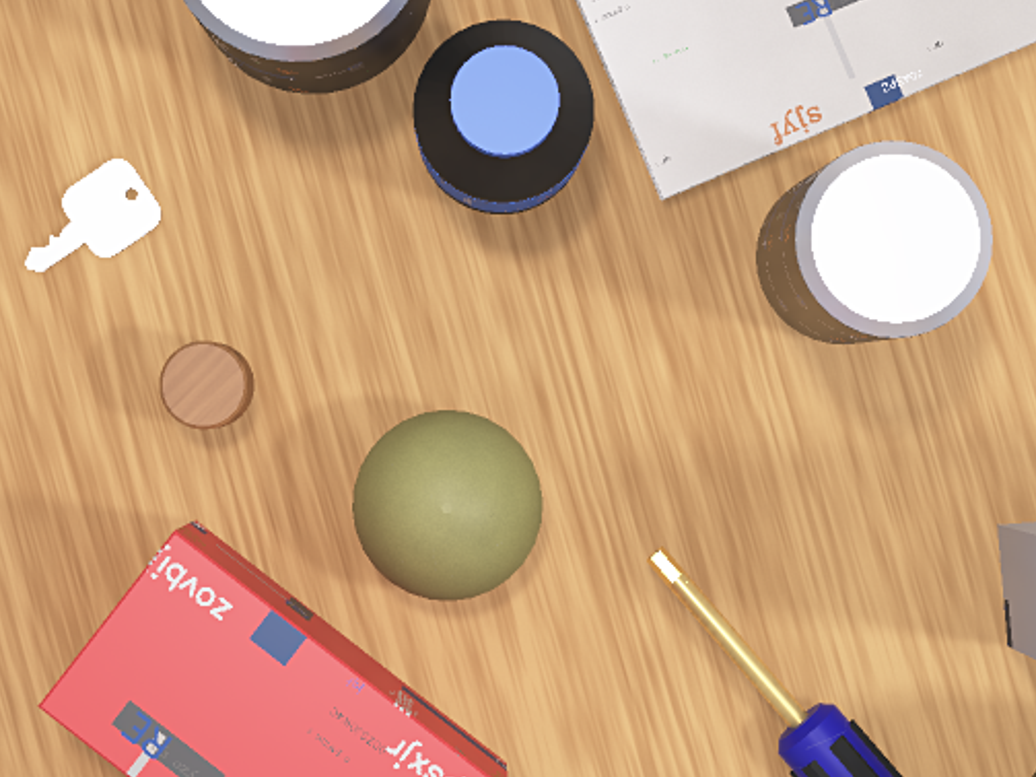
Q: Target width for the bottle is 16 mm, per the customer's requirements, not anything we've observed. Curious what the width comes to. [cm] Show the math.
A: Depth ≈ 95.2 cm
Edges: (420, 75), (582, 156)
Apparent size = √((582 − 420)² + (156 − 75)²) = 181 px
Focal length ≈ 3360 px
Physical size = depth × apparent size ÷ focal length = 95.2 × 181 ÷ 3360 = 5.1 cm
